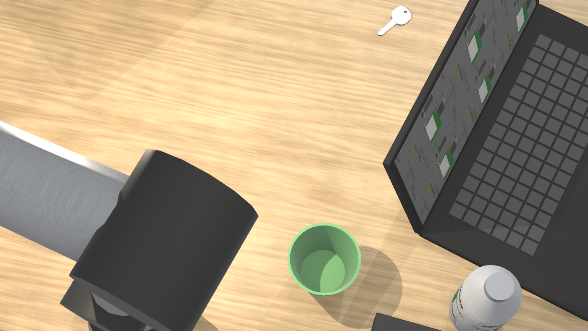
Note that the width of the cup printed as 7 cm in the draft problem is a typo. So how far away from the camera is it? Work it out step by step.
Real size ≈ 8.3 cm
Edges: (298, 233), (350, 285)
Size in pixels = √((350 - 298)² + (285 - 233)²) = 74 px
Focal length ≈ 1150 px
Distance = focal length × real size / size in pixels = 1150 × 8.3 / 74 = 129.0 cm
